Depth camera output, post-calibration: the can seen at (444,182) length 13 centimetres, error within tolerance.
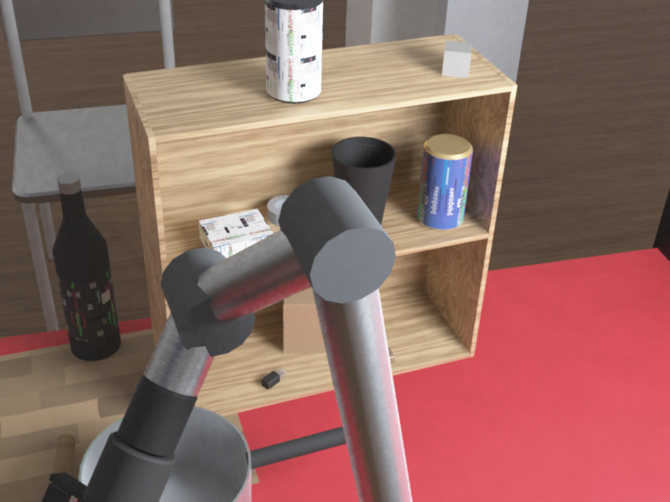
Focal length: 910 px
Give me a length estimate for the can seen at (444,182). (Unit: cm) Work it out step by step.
Physical size = 13.0 cm (given)
Answer: 13.0 cm
